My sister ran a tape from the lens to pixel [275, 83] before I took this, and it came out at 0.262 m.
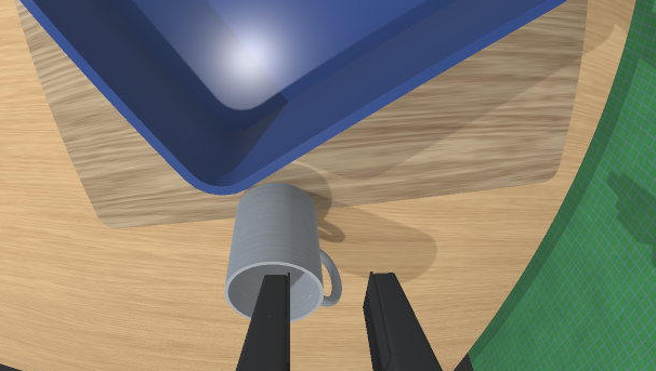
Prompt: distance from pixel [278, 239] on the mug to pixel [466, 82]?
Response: 0.185 m

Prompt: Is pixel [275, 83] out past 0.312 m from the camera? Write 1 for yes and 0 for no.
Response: 0

